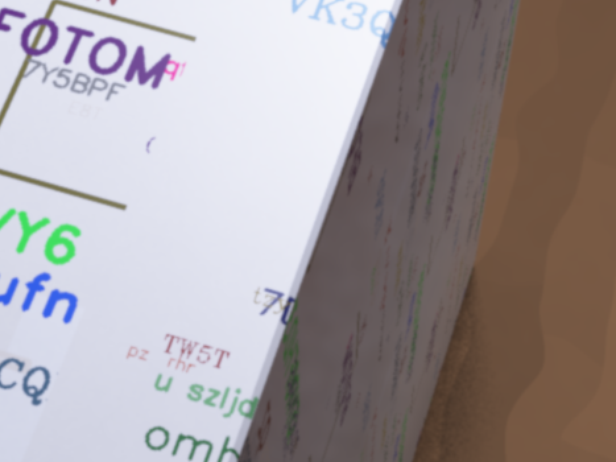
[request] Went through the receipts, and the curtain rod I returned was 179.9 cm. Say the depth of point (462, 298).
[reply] Approximately 55.2 cm
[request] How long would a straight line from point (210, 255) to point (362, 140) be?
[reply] Approximately 2.8 cm
